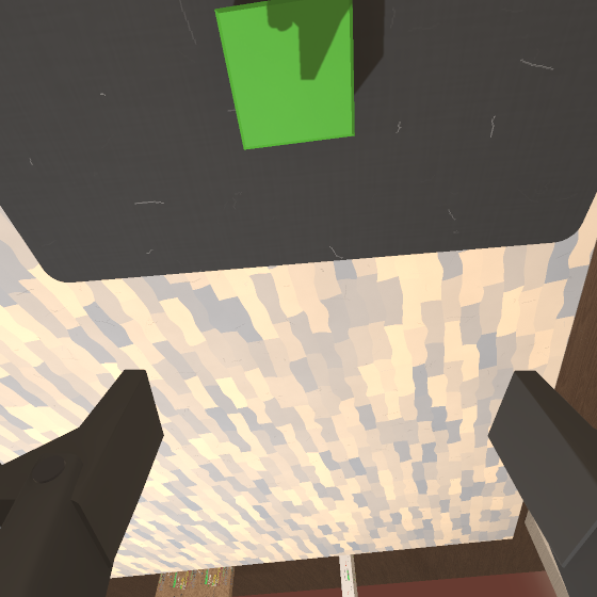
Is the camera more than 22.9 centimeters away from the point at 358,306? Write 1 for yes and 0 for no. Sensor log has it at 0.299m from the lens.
1
